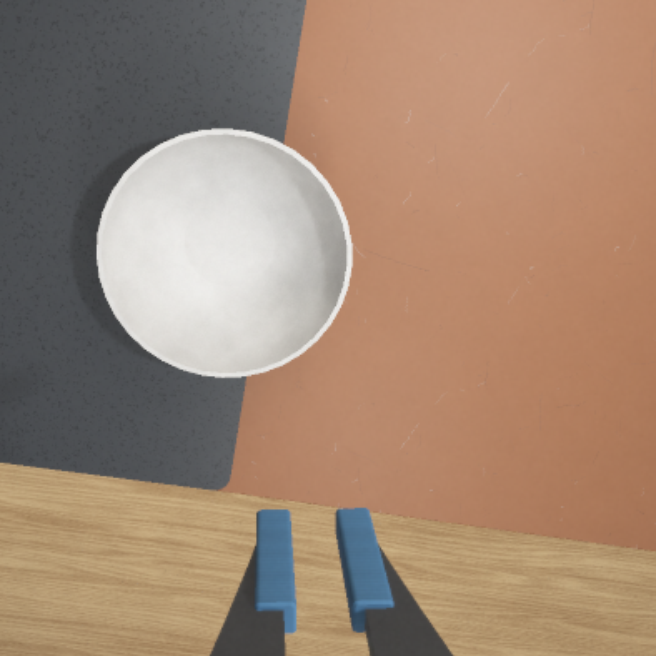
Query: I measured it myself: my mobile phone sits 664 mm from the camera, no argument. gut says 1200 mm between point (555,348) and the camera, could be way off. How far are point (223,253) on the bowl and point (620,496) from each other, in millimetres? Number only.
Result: 362
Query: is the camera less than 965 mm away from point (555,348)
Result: Yes
